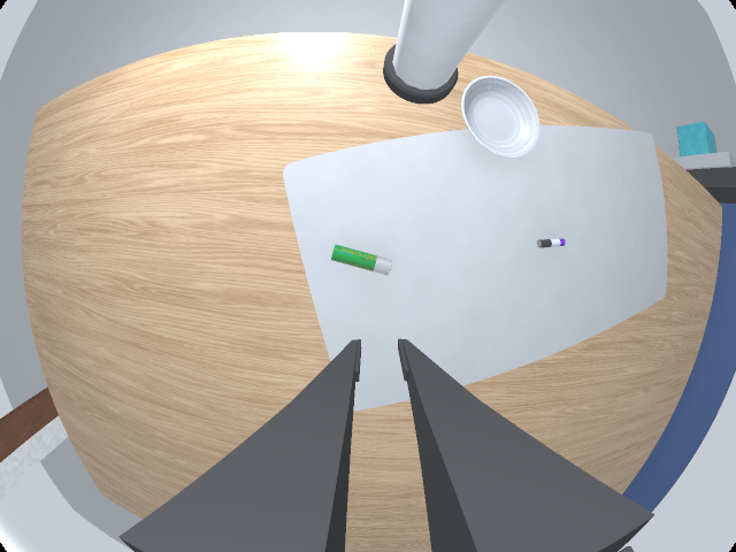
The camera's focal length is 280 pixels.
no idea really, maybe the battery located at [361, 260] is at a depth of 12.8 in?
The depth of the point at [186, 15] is 27.8 in.
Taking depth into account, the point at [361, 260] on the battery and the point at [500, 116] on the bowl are 10 in apart.
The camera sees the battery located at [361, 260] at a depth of 12 in.
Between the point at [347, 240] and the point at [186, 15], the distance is 58 in.
